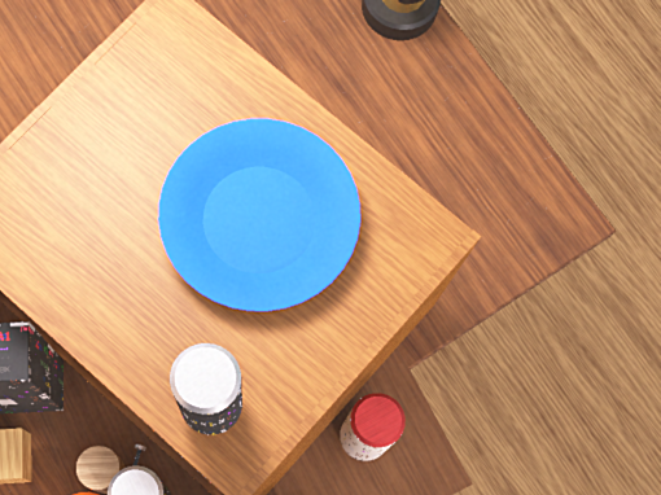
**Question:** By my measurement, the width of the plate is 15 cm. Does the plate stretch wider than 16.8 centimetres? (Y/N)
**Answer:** N

